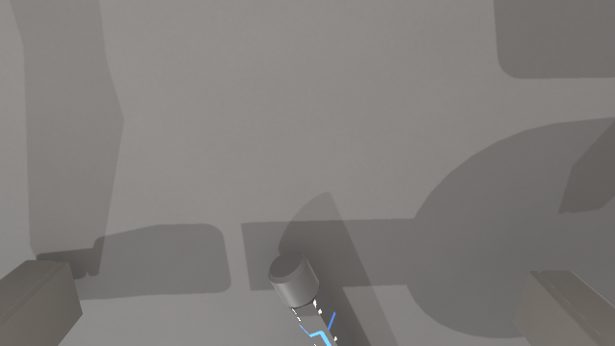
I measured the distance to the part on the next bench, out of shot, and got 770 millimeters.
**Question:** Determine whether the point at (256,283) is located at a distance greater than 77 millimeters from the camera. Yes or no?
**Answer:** yes

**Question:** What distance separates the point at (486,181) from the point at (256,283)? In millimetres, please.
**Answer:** ~65 millimeters

